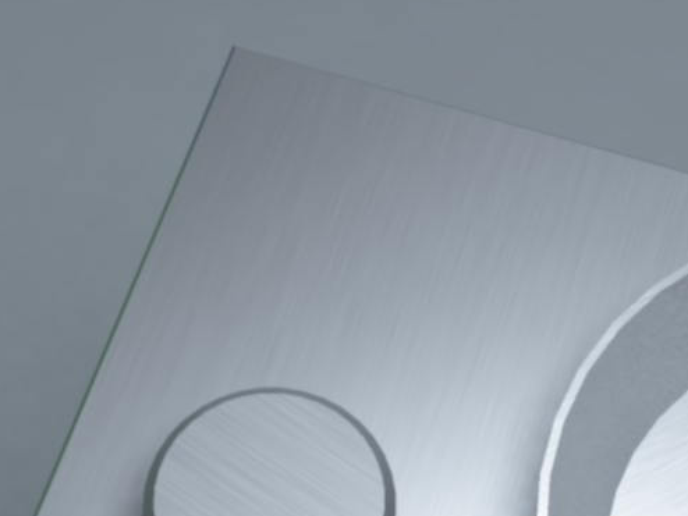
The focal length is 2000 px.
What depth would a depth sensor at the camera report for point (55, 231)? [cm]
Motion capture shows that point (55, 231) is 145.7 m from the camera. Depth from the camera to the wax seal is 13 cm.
145.7 m can't be right. It looks like about 145.7 cm.

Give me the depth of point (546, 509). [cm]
Around 65.2 cm.

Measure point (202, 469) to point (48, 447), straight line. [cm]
Around 72.7 cm.

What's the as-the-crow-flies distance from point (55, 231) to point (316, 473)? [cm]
Around 81.9 cm.

